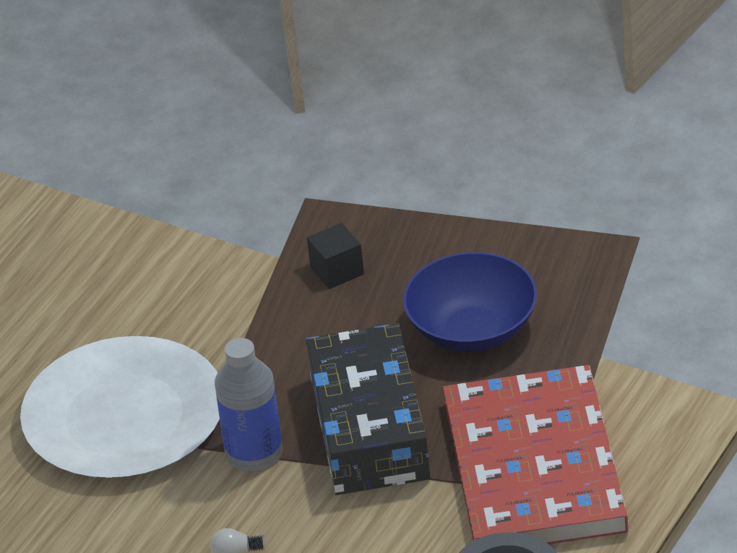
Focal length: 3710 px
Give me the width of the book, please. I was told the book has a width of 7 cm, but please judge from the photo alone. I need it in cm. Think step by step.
Depth ≈ 380.3 cm
Edge pixels: (459, 475), (608, 444)
Size in the image = √((608 - 459)² + (475 - 444)²) = 152 px
Real size = depth · size in the image / focal length = 380.3 · 152 / 3710 = 15.6 cm
